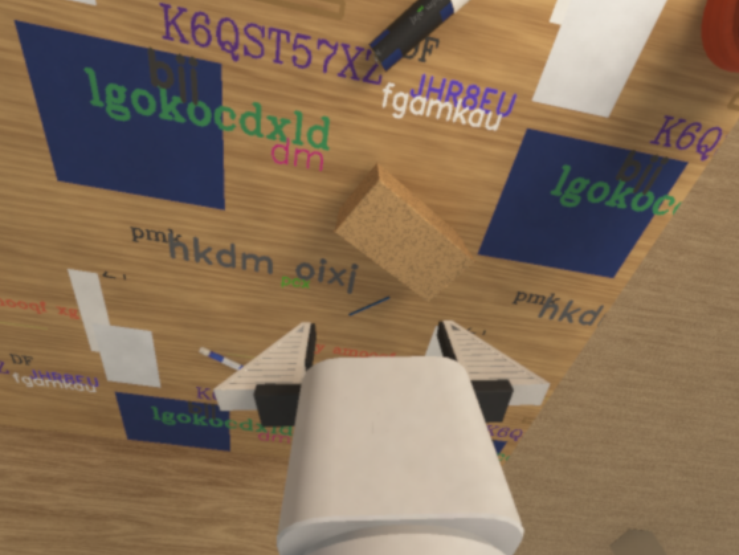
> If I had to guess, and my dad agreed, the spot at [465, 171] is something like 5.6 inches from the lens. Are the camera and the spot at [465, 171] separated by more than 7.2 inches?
yep
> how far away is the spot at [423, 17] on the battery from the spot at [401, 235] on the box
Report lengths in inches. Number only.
5.5
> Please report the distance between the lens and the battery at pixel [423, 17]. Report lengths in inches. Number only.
8.7
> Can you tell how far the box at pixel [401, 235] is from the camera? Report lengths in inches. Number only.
10.2
